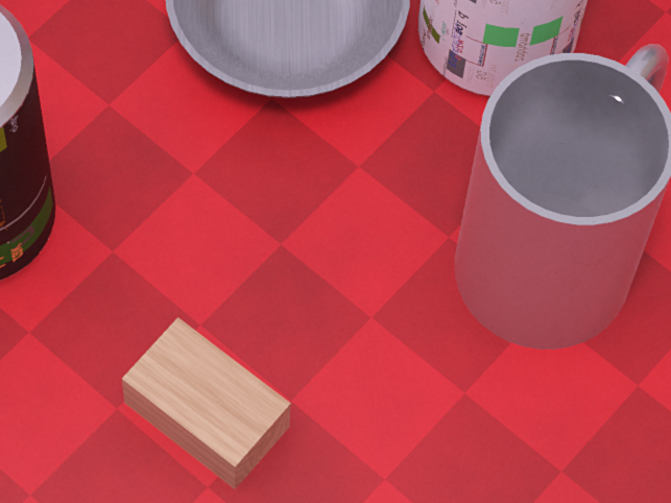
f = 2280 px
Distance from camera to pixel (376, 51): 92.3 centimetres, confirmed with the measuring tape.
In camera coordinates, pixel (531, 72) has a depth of 82.1 centimetres.
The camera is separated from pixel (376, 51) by 92.3 centimetres.
